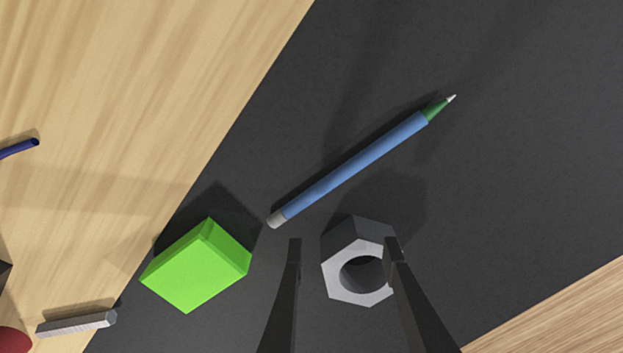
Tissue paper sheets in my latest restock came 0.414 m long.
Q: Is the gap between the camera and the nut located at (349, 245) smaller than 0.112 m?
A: no
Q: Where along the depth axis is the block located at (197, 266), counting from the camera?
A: 0.142 m
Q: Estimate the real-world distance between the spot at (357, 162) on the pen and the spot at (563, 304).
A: 1.632 m
